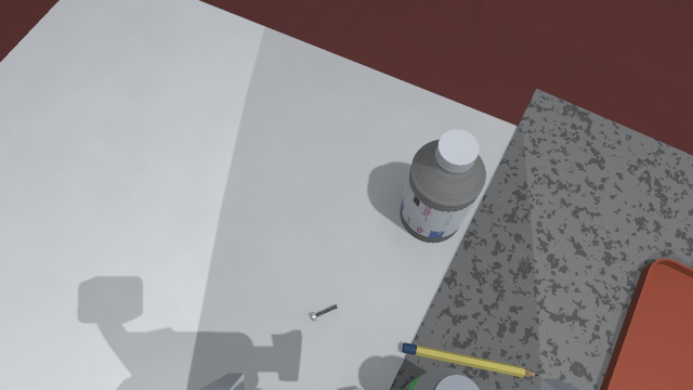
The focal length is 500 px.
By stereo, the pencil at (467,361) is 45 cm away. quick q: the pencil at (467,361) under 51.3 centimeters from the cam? yes
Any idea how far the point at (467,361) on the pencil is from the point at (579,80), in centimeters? 124.6 centimeters
